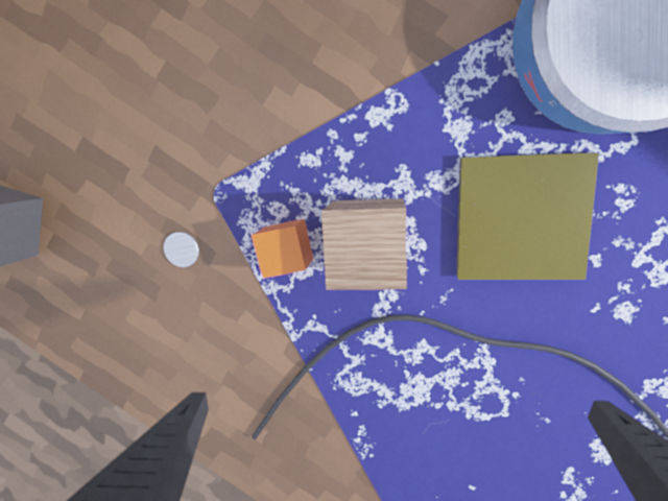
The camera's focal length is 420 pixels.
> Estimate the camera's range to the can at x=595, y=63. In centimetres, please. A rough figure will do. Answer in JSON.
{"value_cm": 16}
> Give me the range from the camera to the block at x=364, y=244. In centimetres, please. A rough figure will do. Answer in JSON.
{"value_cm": 18}
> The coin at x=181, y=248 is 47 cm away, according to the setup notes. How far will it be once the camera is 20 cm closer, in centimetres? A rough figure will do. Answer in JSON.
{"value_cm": 27}
